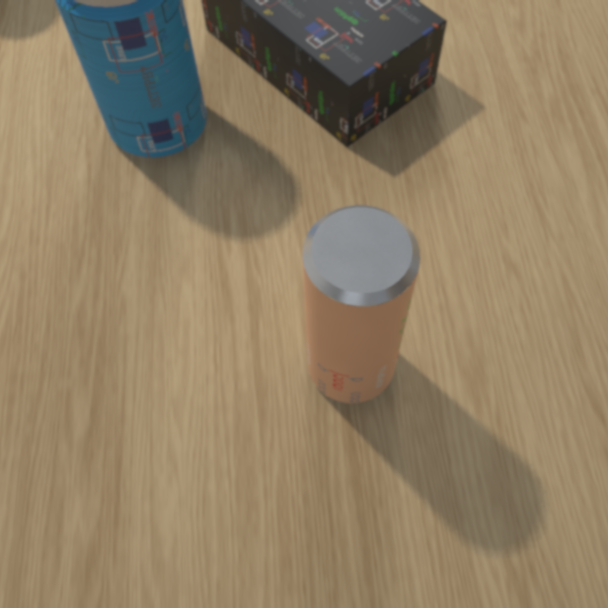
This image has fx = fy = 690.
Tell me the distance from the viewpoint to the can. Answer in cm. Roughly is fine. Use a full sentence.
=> The camera sees the can at a depth of 30 cm.
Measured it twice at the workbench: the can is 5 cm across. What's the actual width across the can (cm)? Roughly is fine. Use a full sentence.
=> The physical width of the can comes out to 5 cm.
